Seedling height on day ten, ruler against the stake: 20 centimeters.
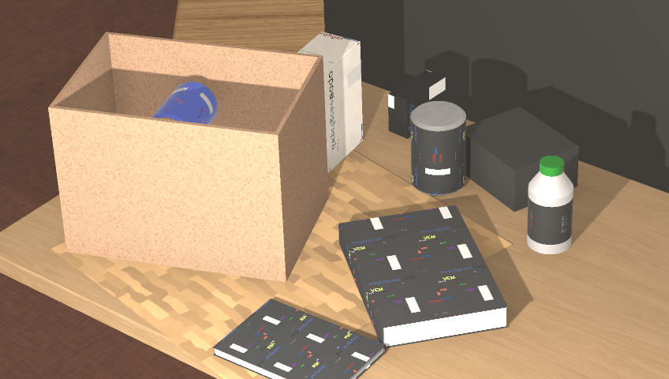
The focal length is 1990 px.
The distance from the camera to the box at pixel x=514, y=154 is 265 centimeters.
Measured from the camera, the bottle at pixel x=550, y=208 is 253 centimeters away.
